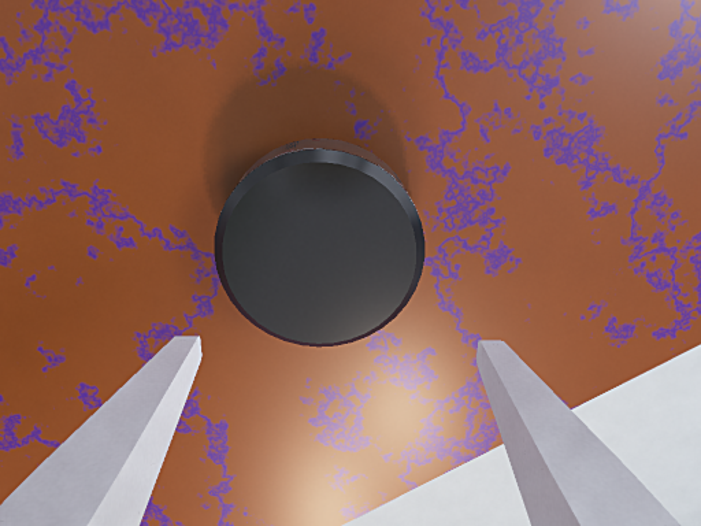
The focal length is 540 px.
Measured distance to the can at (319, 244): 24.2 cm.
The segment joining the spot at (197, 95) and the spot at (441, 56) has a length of 11.6 cm.
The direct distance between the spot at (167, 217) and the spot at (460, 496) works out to 147.6 cm.
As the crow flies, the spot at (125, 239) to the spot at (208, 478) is 16.3 cm.
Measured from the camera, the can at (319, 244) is 24.2 cm away.
